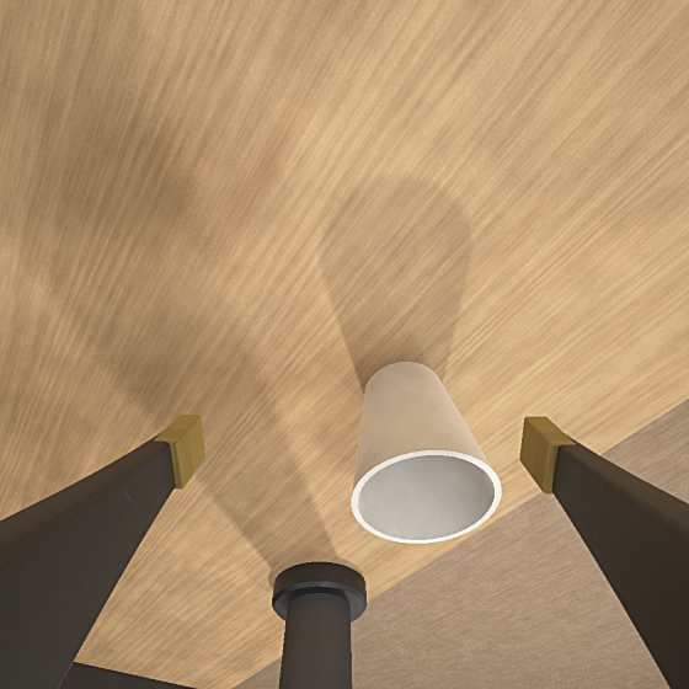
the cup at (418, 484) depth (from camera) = 22 centimetres
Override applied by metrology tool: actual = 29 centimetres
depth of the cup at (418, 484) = 29 centimetres
